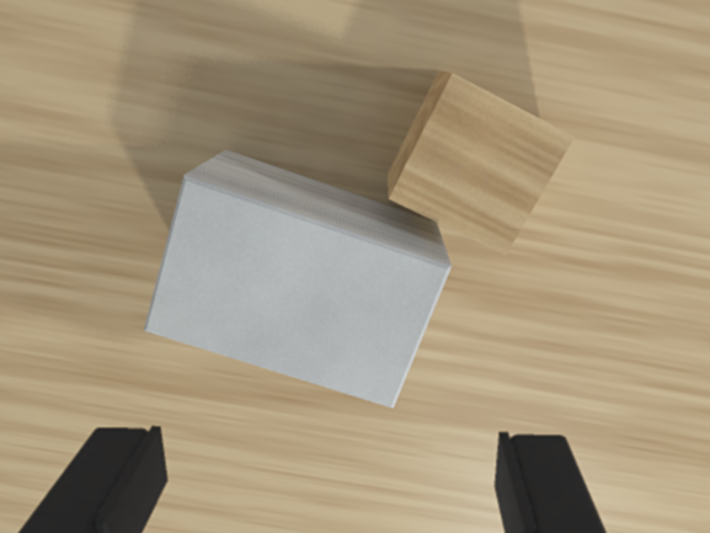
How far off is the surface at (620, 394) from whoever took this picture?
9.7 inches
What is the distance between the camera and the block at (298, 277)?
7.1 inches
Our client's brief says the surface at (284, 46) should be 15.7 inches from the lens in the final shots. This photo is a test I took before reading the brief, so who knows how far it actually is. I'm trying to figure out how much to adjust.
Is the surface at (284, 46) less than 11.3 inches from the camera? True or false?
True
